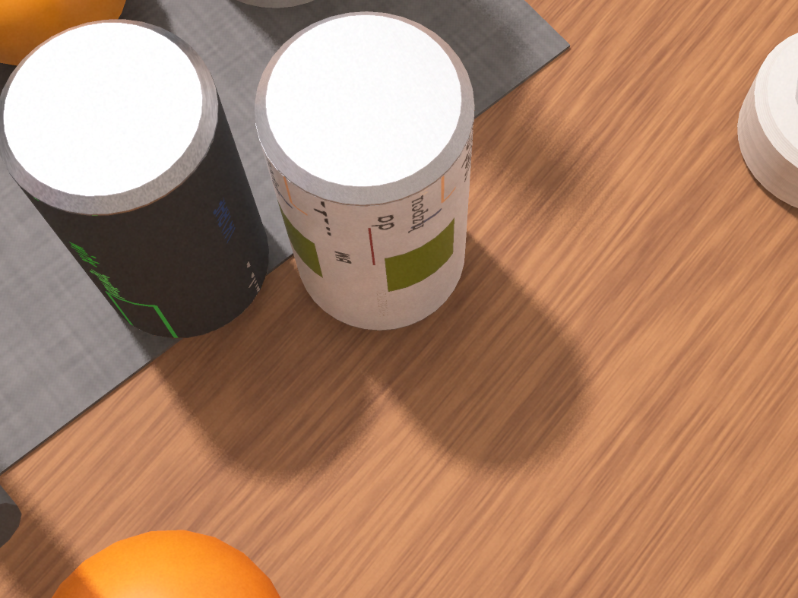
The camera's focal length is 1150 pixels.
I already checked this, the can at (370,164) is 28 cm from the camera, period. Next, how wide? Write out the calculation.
Distance from the camera = 28.0 cm (from the question)
Opposite edges: (277, 199), (472, 140)
Apparent size = sqrt((472 - 277)^2 + (199 - 140)^2) = 204 px
Physical size = distance from the camera * apparent size / focal length = 28.0 * 204 / 1150 = 5.0 cm
